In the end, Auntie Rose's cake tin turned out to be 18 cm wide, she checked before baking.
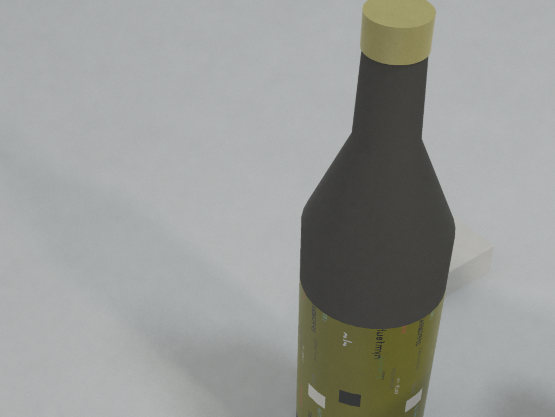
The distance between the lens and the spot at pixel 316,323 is 45 cm.
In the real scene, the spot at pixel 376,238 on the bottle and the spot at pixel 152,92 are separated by 51 cm, point to point.
